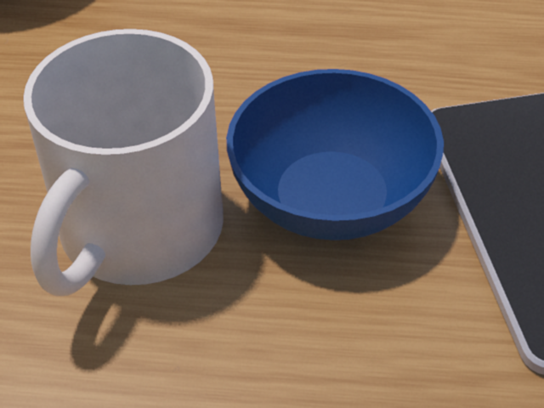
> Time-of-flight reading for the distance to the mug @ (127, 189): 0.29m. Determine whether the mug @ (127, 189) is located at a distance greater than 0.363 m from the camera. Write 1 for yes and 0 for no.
0
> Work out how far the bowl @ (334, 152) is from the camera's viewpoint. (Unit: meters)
0.359
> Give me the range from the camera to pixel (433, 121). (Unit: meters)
0.333
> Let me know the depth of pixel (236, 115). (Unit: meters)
0.337
